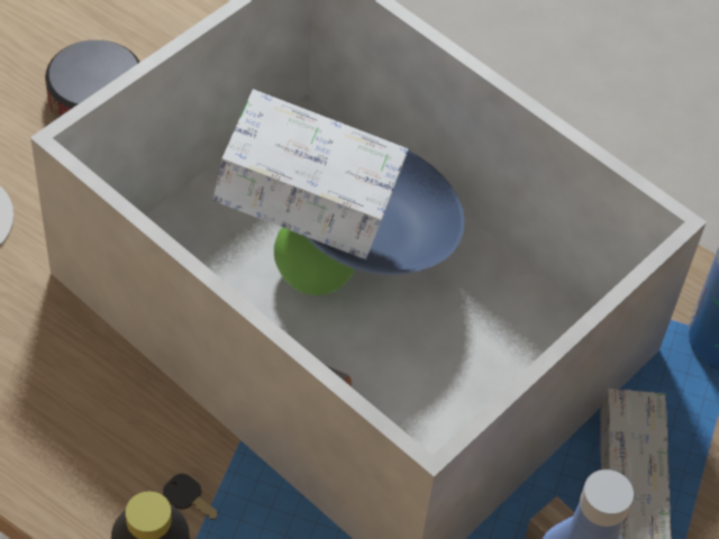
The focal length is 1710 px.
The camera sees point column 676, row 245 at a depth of 123.4 centimeters.
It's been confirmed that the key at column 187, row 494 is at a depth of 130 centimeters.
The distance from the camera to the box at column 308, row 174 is 126.6 centimeters.
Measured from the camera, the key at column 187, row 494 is 130 centimeters away.
